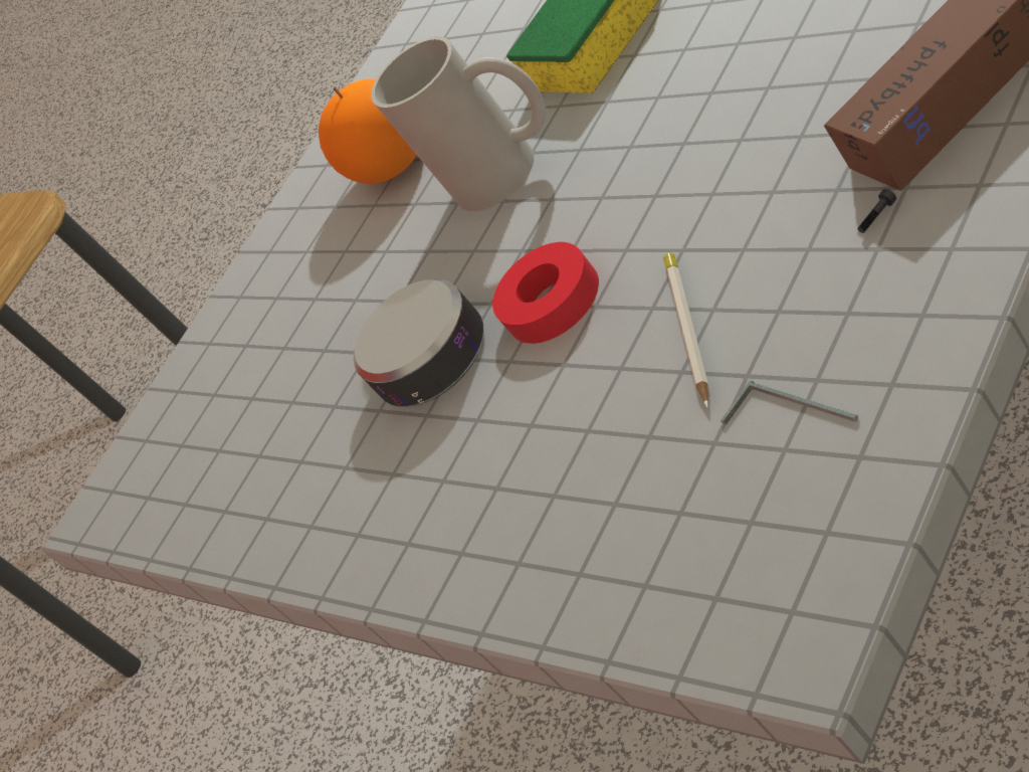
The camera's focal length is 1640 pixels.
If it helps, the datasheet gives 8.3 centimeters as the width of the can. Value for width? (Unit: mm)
83
